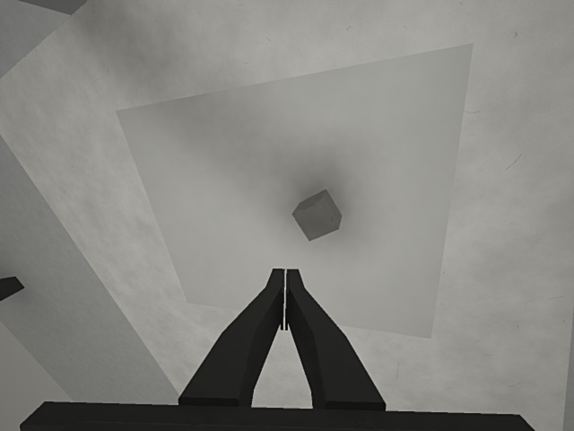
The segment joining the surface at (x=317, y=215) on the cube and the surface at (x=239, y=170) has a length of 0.124 metres.
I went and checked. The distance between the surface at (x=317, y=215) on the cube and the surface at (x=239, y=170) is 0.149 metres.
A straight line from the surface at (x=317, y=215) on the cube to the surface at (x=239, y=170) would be 0.149 metres long.
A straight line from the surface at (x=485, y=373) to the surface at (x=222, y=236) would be 0.506 metres long.
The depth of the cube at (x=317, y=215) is 0.324 metres.
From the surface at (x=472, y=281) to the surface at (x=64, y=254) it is 3.07 metres.
